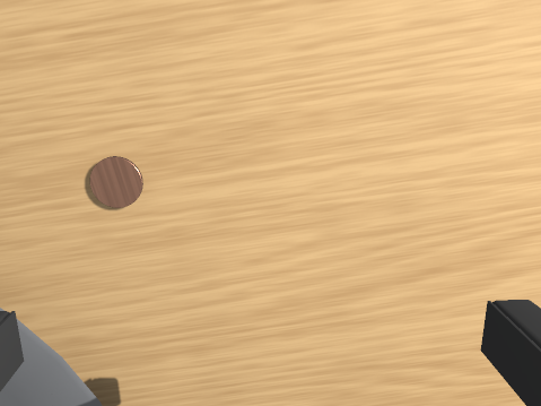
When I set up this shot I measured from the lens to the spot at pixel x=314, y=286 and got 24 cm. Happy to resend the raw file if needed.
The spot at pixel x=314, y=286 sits 24 cm from the camera.
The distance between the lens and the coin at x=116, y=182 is 22 cm.
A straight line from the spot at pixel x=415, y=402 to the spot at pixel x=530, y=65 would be 18 cm long.
